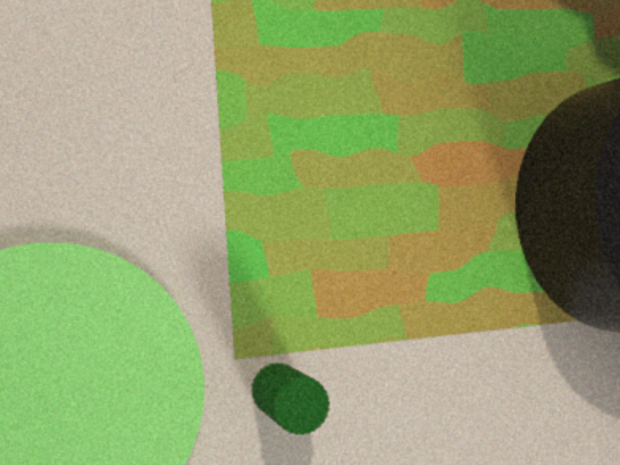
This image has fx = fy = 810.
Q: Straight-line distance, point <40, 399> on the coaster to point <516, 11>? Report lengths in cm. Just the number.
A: 21.9
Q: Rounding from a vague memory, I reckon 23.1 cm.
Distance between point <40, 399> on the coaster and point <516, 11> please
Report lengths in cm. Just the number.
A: 21.9
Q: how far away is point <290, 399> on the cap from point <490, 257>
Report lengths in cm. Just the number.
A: 10.1
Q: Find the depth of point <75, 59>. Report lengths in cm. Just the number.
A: 25.9
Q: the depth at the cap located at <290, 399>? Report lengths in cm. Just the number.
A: 24.7
